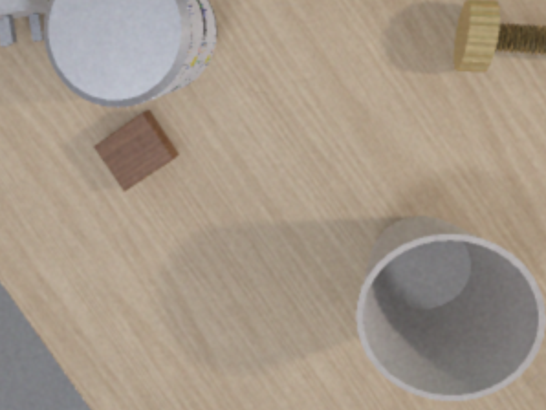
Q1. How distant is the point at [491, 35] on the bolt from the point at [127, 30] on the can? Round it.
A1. Close to 19 cm.

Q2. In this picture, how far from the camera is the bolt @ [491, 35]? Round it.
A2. 41 cm or so.

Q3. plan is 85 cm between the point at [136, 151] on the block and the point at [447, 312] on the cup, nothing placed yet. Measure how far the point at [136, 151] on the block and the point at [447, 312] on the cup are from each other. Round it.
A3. Straight line: 21 cm.

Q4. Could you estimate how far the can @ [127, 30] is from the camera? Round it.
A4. That's 35 cm.

